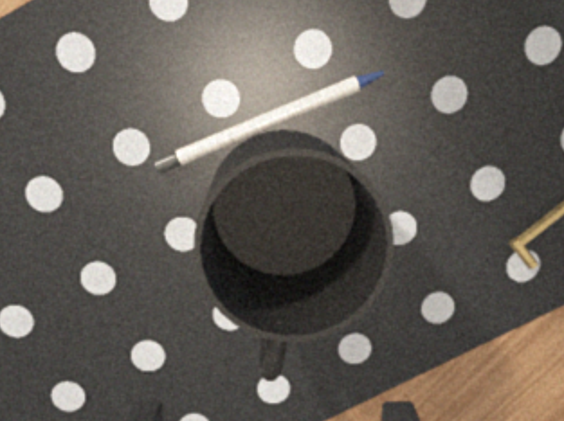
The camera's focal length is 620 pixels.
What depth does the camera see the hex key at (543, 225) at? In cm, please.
35.4
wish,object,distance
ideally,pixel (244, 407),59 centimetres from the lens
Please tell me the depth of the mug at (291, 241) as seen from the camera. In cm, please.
35.1
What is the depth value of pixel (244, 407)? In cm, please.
37.6
